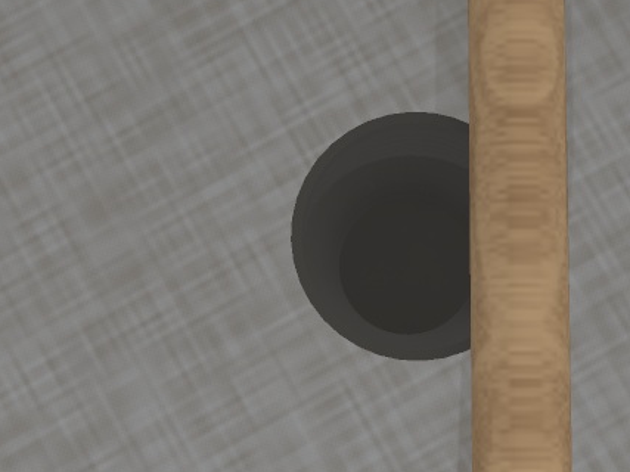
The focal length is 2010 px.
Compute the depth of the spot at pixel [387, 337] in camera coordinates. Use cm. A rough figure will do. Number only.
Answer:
62
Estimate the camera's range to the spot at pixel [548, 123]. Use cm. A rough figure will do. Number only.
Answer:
56
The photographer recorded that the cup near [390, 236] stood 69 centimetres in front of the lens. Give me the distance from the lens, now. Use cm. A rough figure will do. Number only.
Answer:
69
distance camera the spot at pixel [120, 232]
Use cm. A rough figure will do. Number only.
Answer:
81
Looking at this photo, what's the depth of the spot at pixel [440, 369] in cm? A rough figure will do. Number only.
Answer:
80
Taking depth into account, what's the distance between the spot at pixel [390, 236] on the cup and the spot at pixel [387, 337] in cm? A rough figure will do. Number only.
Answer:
5
